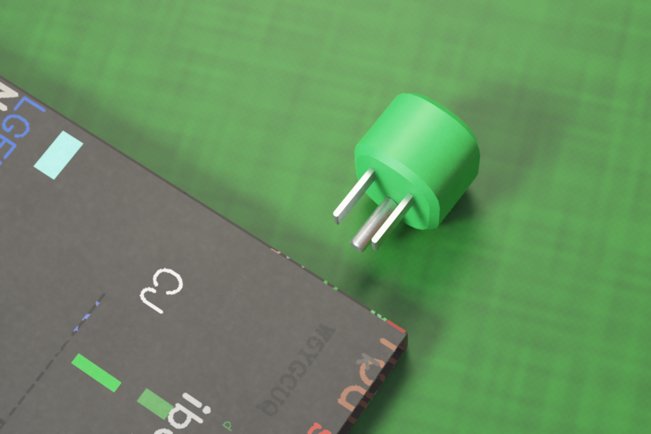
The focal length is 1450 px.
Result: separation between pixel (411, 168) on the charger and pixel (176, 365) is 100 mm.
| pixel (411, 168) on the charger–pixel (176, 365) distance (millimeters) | 100 |
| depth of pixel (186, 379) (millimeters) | 471 |
